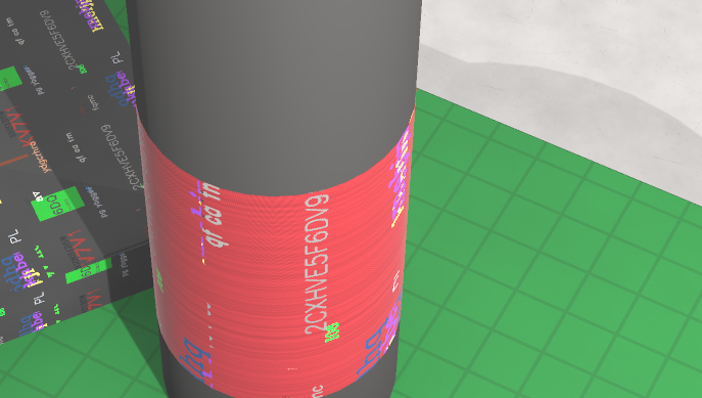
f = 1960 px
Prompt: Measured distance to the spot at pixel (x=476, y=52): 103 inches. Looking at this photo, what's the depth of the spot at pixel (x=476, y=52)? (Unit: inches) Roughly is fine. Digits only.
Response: 103

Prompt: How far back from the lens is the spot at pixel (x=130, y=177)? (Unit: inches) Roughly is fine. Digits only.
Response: 37

